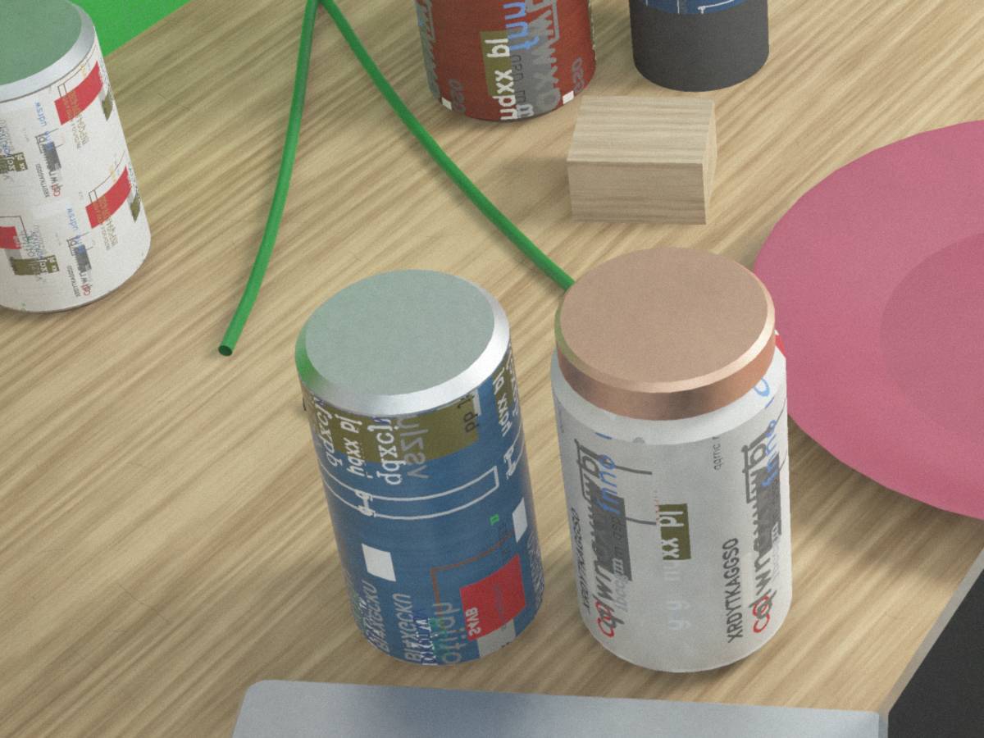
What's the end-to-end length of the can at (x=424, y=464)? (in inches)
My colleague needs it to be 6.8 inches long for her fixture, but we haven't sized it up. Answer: 5.2 inches
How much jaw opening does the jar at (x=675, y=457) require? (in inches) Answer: 2.7 inches
